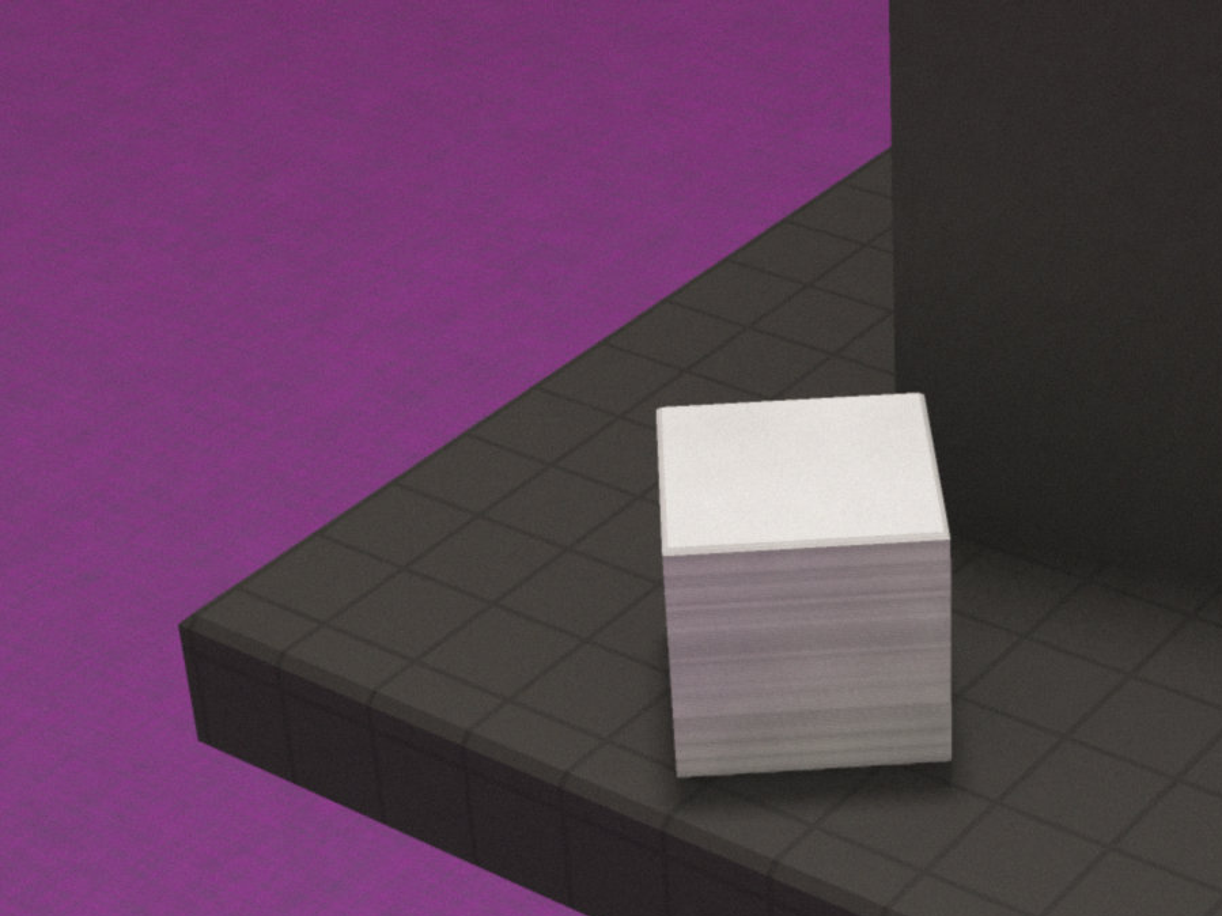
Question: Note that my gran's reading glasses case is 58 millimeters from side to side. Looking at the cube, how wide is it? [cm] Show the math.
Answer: Distance ~ 49.8 cm
Opposite edges: (666, 593), (949, 576)
Span in the image = sqrt((949 - 666)**2 + (593 - 576)**2) = 284 px
Focal length ~ 3140 px
True span = distance * span in the image / focal length = 49.8 * 284 / 3140 = 4.5 cm
